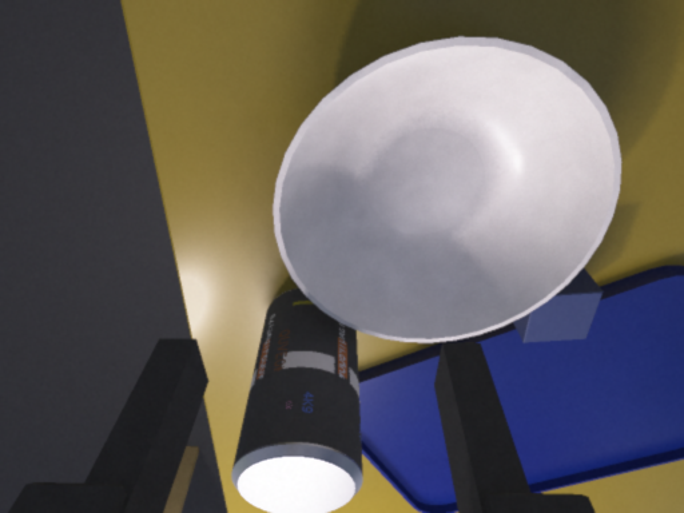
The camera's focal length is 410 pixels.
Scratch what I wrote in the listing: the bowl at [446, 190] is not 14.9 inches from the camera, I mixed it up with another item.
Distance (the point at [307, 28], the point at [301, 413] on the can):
7.3 inches.
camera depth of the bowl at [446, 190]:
9.5 inches.
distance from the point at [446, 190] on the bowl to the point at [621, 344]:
7.9 inches.
